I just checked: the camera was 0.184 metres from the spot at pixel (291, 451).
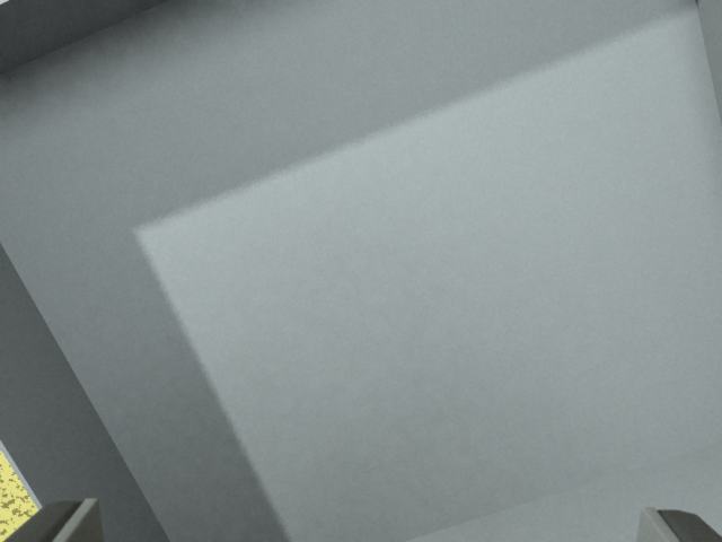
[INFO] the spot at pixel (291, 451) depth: 0.184 metres
